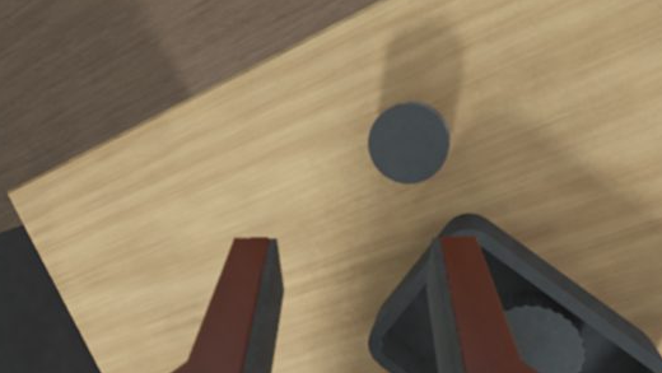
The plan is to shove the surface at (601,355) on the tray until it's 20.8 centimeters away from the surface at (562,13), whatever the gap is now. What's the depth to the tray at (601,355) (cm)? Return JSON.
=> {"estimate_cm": 21.3}
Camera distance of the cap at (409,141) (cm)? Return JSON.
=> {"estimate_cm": 20.1}
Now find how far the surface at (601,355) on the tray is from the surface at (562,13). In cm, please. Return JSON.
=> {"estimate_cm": 14.5}
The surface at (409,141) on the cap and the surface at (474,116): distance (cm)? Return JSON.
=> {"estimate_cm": 3.1}
